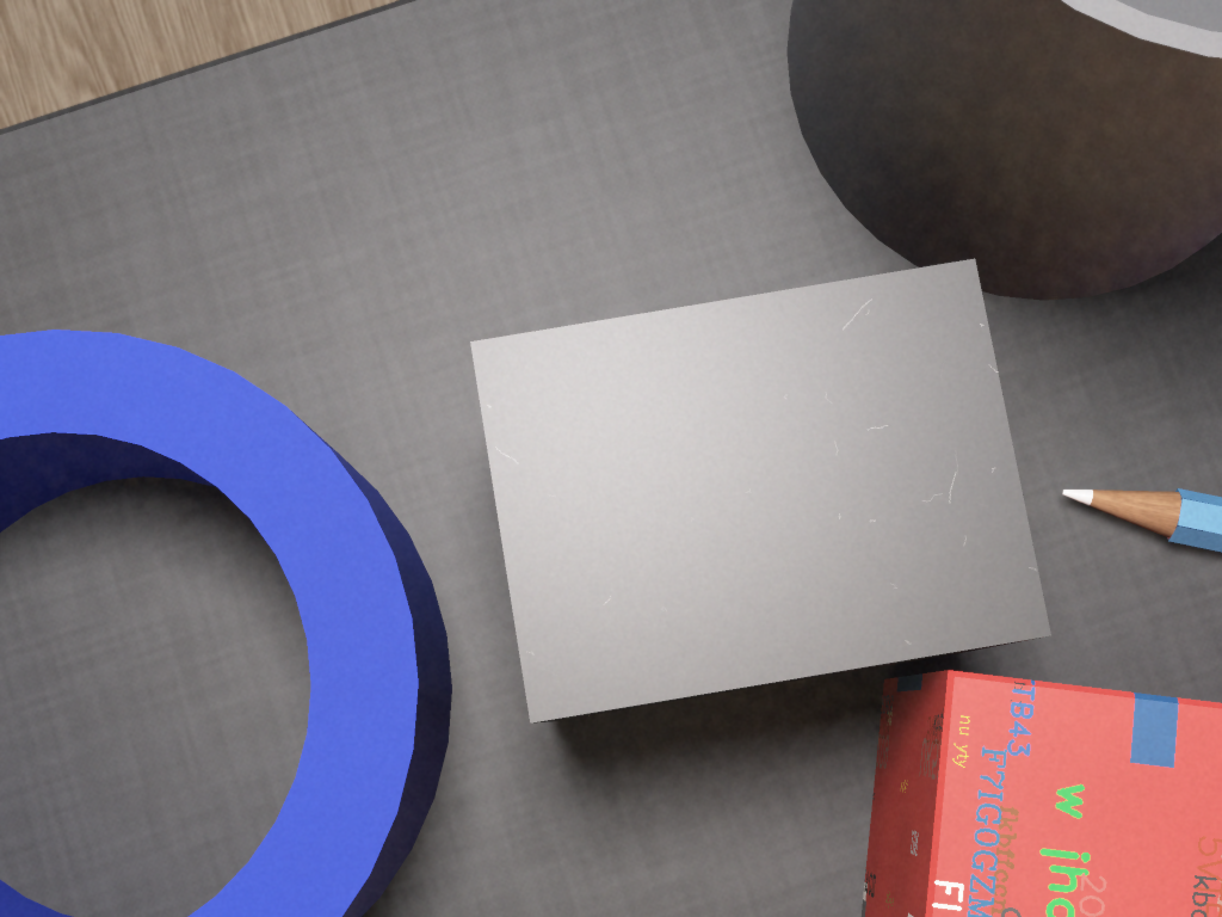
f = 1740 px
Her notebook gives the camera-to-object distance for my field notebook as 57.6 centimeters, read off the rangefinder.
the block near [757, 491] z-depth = 23.7 centimeters
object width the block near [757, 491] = 7.1 centimeters
